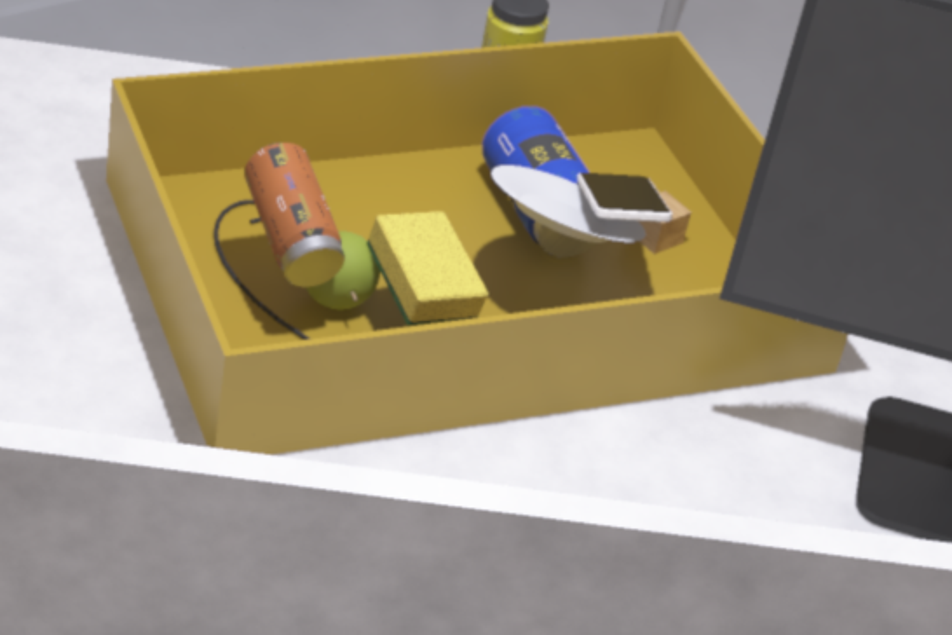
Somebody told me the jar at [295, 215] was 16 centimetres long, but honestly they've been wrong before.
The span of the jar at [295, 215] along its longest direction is 14 centimetres.
